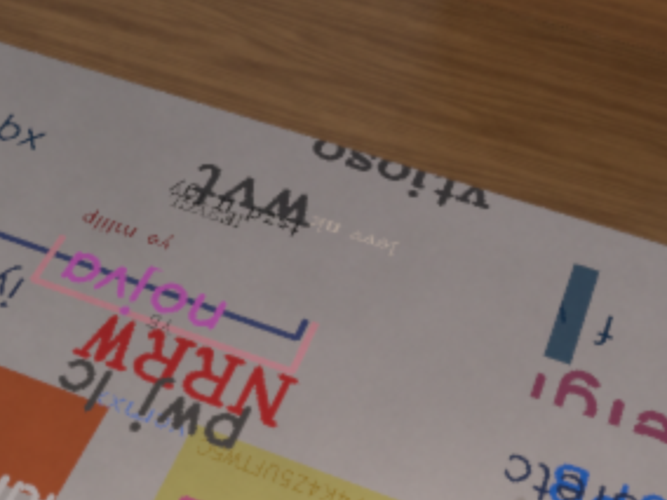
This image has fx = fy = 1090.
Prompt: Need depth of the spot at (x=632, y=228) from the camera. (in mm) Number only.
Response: 1376

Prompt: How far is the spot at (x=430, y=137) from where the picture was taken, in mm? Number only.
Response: 1462

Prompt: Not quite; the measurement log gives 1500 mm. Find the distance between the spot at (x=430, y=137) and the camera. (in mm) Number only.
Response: 1500

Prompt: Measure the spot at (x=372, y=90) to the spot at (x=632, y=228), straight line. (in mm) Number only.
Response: 408

